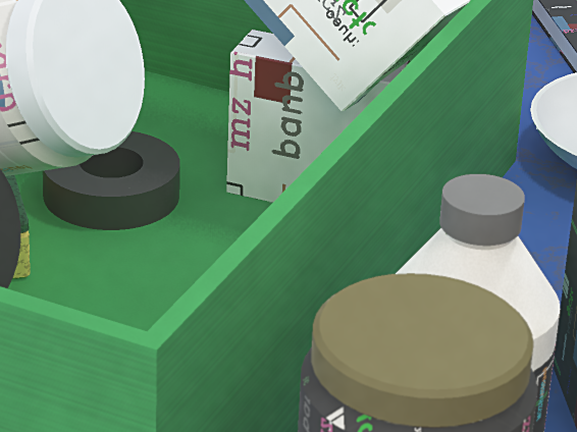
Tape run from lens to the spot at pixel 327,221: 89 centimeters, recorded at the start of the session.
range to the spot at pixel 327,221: 89 centimeters
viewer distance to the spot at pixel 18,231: 92 centimeters
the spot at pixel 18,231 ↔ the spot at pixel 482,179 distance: 23 centimeters
